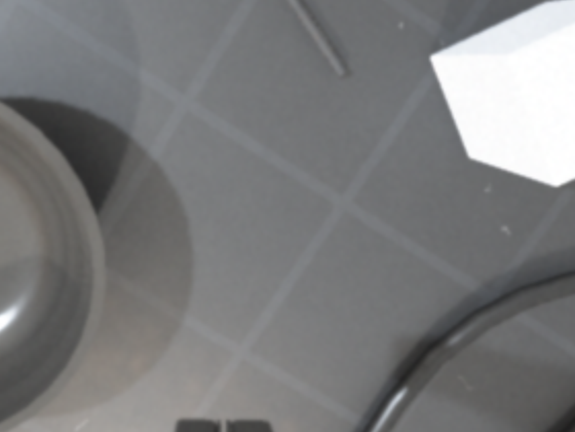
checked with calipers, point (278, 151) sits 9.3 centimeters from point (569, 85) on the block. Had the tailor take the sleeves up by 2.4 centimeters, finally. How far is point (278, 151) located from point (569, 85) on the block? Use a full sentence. Point (569, 85) on the block and point (278, 151) are 9.3 centimeters apart.
